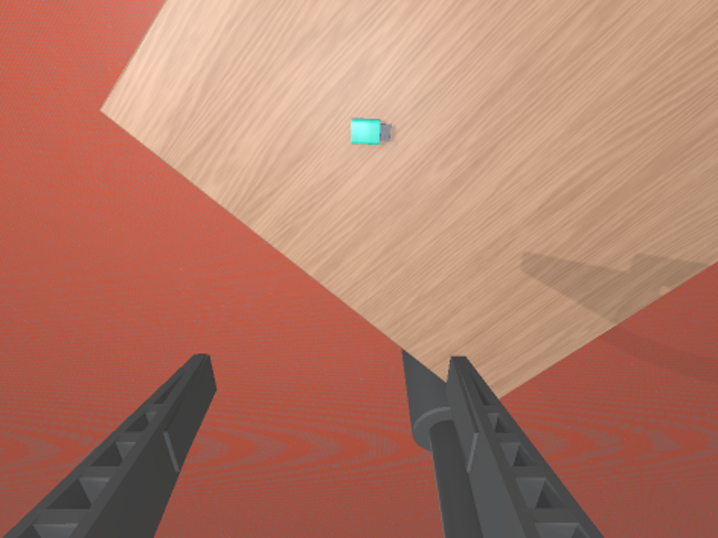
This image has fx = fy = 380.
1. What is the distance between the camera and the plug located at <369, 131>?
around 32.9 centimeters
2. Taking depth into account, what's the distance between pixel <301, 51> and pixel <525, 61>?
around 18.1 centimeters
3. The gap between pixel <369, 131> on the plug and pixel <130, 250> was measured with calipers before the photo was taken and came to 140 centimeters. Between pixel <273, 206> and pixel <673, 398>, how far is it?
around 220.1 centimeters
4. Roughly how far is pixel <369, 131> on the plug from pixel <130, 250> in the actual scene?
140 centimeters
